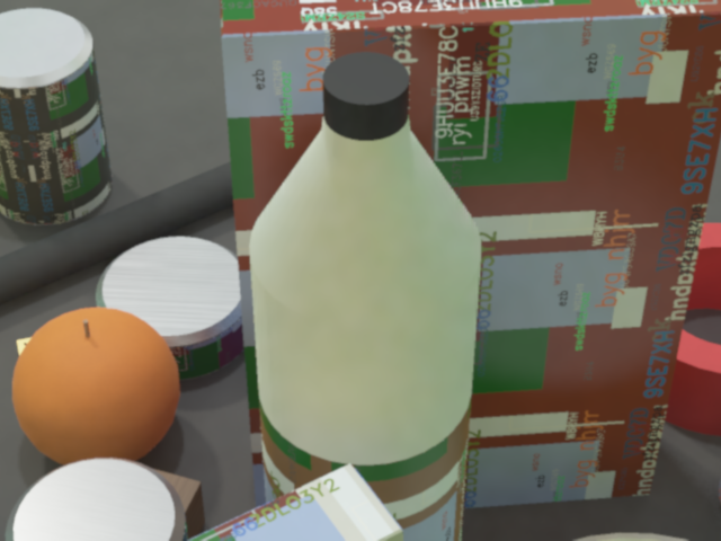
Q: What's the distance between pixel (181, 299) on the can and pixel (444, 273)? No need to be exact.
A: Around 31cm, point to point.
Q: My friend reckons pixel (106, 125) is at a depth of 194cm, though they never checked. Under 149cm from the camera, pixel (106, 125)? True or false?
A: true
